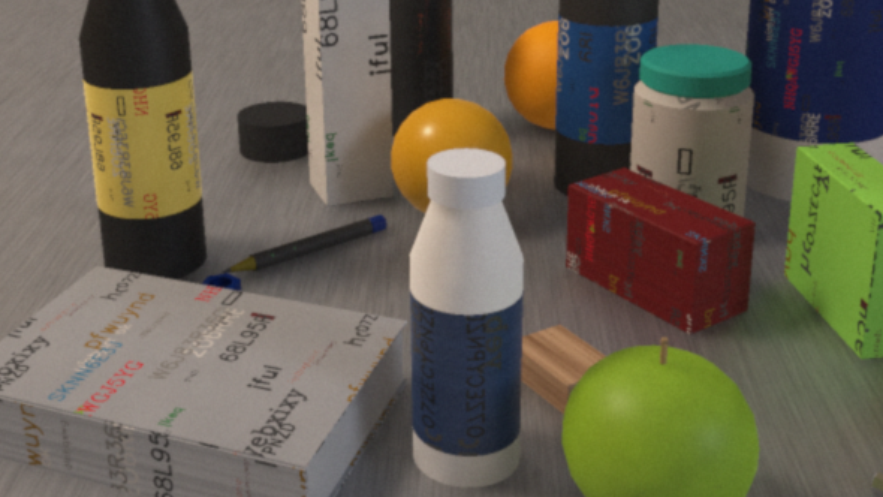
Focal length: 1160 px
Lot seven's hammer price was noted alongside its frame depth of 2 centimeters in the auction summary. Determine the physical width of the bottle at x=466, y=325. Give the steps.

Distance ~ 46.0 cm
Endpoints: (410, 318), (521, 318)
Size in pixels = 521 - 410 = 111 px
True size = distance * size in pixels / focal length = 46.0 * 111 / 1160 = 4.4 cm
